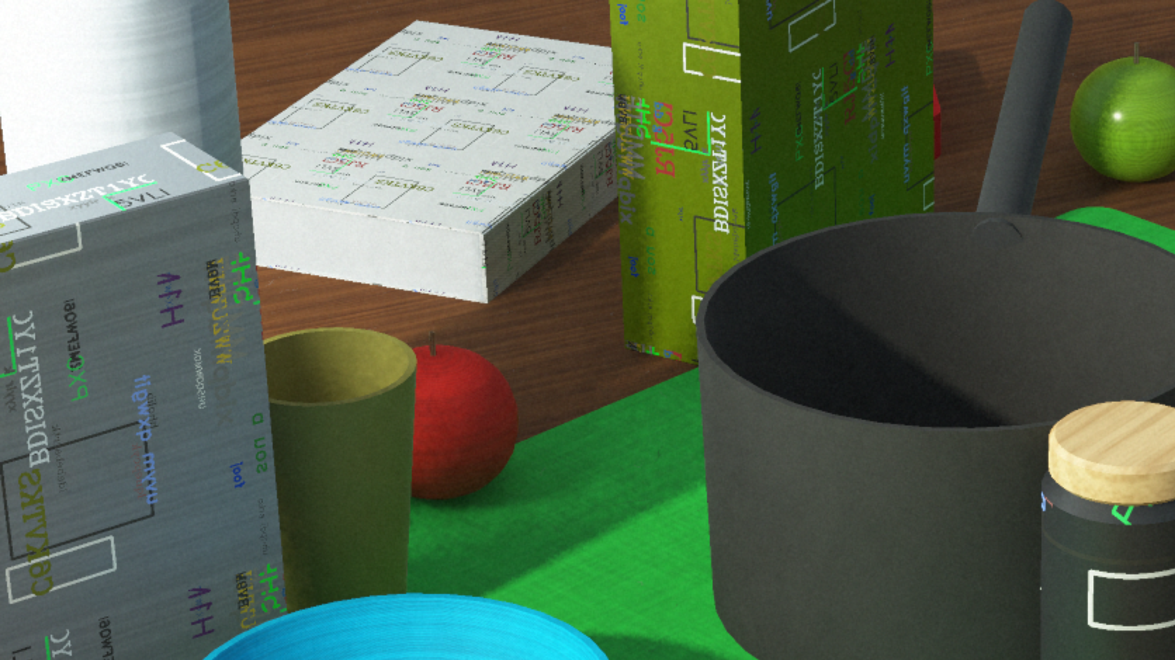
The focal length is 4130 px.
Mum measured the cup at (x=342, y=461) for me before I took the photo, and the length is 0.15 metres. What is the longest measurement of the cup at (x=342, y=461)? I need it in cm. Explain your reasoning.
Physical size = 15.0 cm (given)
So the length is 15.0 cm.
